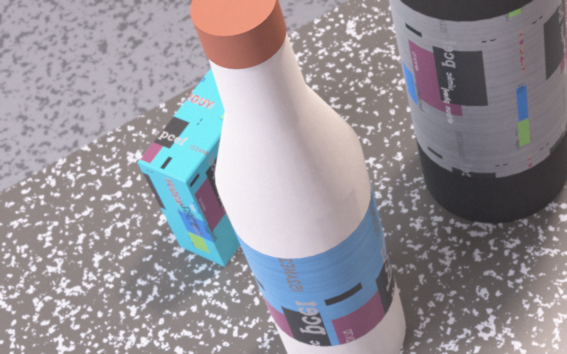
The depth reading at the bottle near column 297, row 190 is 45.5 centimeters.
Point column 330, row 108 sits 46.8 centimeters from the camera.
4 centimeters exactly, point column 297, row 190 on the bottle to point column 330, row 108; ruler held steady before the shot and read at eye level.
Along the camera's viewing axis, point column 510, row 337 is 61.8 centimeters out.
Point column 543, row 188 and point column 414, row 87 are 10.1 centimeters apart.
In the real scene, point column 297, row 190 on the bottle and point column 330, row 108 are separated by 4 centimeters, point to point.
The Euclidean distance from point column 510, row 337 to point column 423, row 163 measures 10.7 centimeters.
